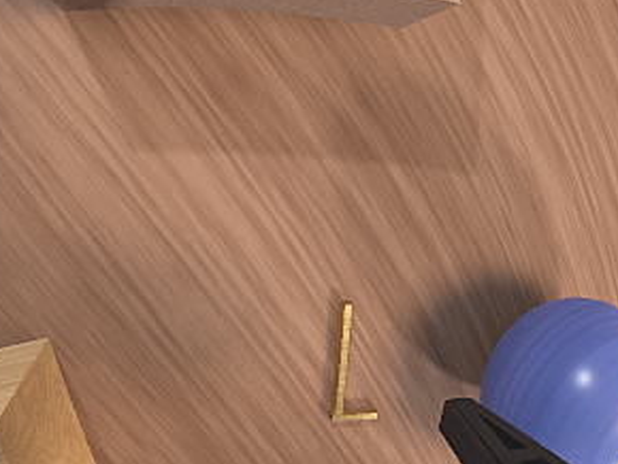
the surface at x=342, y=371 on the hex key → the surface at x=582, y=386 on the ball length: 8 centimetres
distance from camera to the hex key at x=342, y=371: 16 centimetres
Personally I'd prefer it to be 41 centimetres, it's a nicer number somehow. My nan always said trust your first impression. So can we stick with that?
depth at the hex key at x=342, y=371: 16 centimetres
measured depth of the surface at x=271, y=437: 17 centimetres
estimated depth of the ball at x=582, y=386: 12 centimetres
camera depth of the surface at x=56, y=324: 14 centimetres
